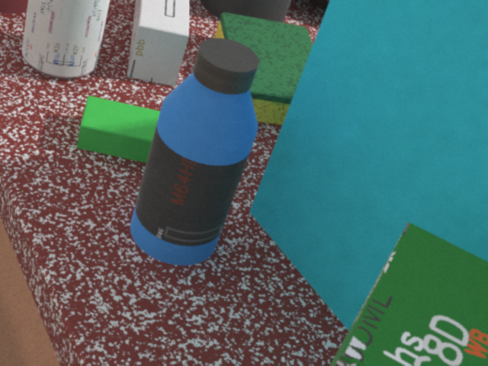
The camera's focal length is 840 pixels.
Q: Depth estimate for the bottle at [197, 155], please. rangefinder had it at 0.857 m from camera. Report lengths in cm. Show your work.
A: Distance ≈ 85.7 cm, as given
Answer: 85.7 cm
